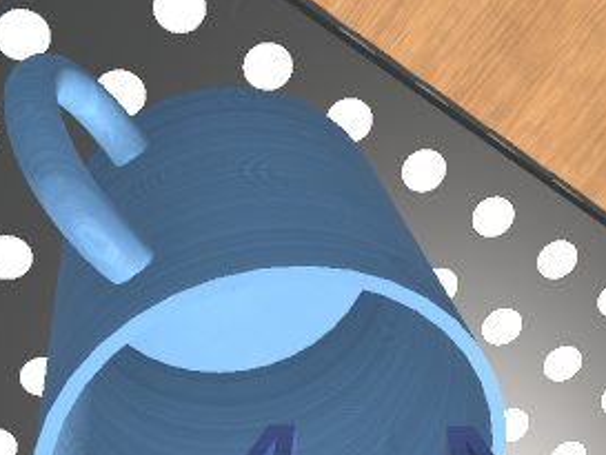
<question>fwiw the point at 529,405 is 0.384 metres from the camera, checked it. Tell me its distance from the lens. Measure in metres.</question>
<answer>0.384 metres</answer>
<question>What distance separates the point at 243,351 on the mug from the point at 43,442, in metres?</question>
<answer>0.141 metres</answer>
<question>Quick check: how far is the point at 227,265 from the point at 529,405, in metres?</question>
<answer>0.217 metres</answer>
